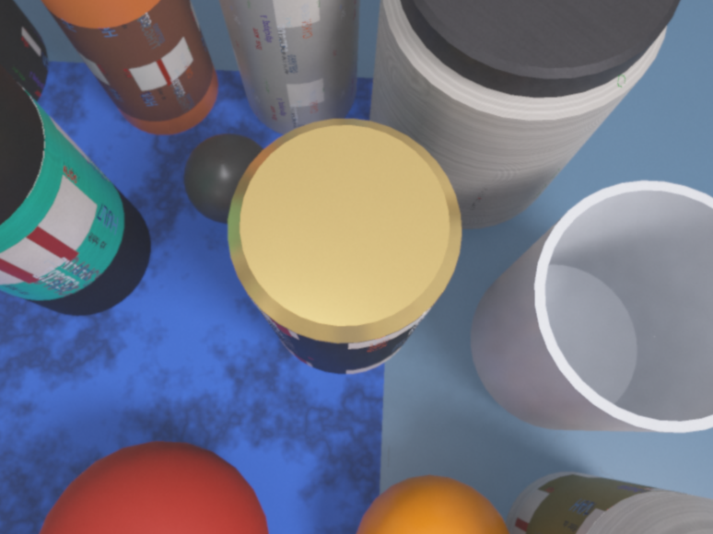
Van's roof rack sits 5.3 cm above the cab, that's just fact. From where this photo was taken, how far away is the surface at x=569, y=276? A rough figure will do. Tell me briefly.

Along the camera's viewing axis, the surface at x=569, y=276 is 31 cm out.

